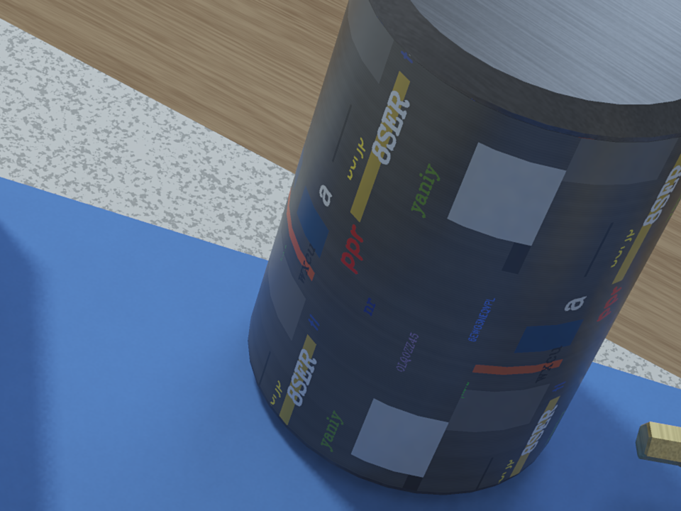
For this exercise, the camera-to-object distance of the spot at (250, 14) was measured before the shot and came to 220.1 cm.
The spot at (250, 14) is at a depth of 220.1 cm.
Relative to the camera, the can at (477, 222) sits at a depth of 36.6 cm.
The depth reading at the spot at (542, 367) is 40.6 cm.
